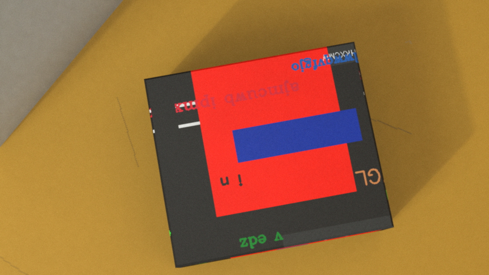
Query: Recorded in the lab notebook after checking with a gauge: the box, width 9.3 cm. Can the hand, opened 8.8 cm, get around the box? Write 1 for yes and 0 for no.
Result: 0
